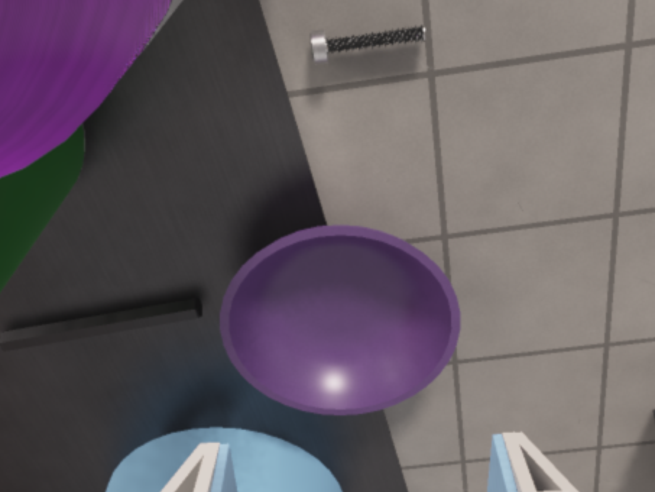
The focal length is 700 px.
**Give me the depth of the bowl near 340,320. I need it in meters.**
I'd estimate 0.254 metres.

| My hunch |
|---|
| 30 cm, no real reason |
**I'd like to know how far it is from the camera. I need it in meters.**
Estimated at 0.254 metres.

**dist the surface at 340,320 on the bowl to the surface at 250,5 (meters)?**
Around 0.114 metres, point to point.

